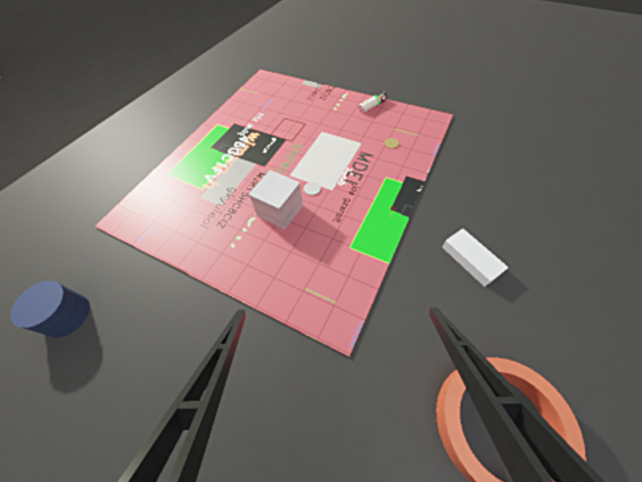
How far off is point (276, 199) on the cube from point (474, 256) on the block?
22.1cm.

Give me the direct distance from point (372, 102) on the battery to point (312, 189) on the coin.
18.8cm.

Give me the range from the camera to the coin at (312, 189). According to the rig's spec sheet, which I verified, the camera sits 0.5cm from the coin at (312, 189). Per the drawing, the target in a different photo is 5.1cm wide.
That 0.5cm doesn't fit this picture. I'd estimate 38.8cm.

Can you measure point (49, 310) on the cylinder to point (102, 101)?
190.6cm.

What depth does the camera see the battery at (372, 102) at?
46.1cm.

